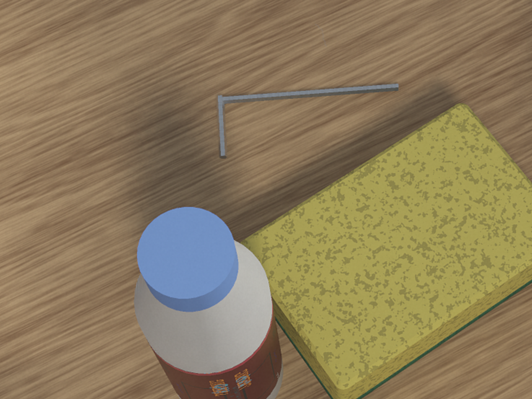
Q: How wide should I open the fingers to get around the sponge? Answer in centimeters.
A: 8
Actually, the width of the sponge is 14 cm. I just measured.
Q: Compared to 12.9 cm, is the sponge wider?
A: Yes
